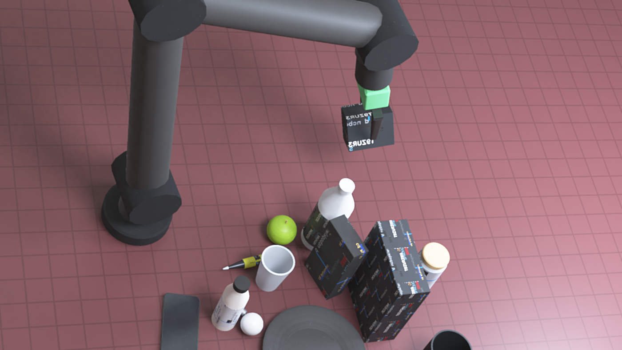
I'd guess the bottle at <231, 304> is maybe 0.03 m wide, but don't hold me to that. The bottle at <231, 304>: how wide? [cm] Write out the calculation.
Depth ~ 233.7 cm
Edge pixels: (220, 297), (243, 308)
Apparent size = sqrt((243 - 220)**2 + (308 - 297)**2) = 25 px
Focal length ~ 1280 px
Real size = depth * apparent size / focal length = 233.7 * 25 / 1280 = 4.6 cm
